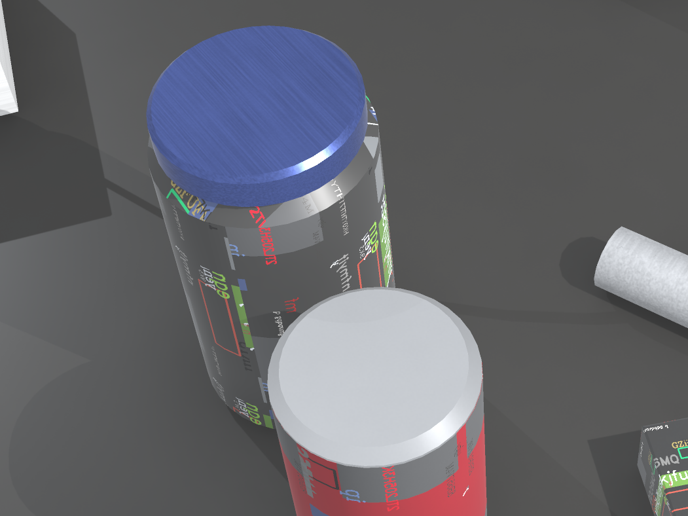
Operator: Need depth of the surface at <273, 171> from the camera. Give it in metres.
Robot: 0.465m
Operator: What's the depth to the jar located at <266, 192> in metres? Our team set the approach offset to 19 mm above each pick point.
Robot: 0.469m
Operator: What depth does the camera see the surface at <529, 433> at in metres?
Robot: 0.57m
